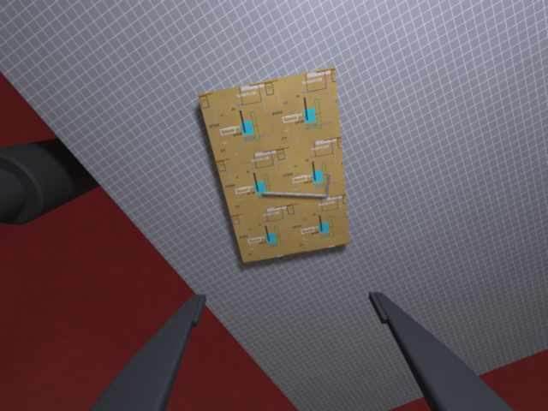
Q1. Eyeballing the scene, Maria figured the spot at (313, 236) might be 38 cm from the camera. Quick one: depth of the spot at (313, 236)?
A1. about 34.2 cm

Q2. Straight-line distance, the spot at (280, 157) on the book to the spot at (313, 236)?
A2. about 11.5 cm

